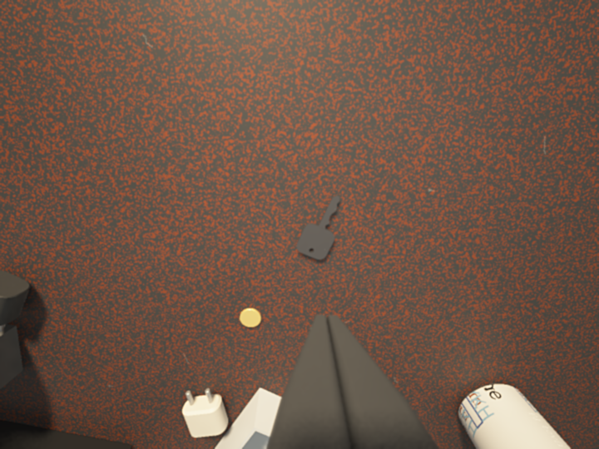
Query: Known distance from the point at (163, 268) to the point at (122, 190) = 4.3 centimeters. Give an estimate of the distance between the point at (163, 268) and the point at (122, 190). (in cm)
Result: 4.3
